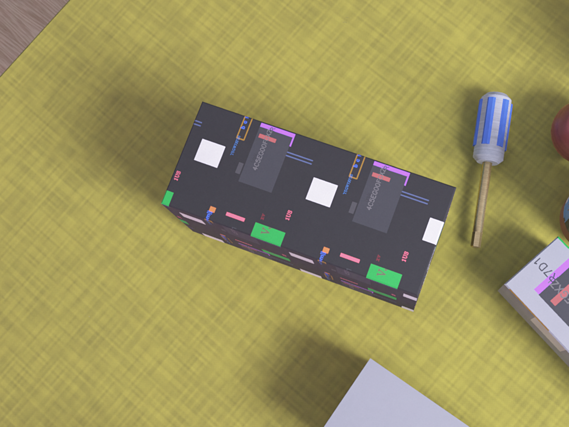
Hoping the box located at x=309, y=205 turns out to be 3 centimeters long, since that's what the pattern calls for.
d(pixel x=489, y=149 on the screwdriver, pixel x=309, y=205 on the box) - 14 centimeters
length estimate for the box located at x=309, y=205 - 16 centimeters
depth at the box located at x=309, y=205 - 54 centimeters
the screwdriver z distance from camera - 61 centimeters
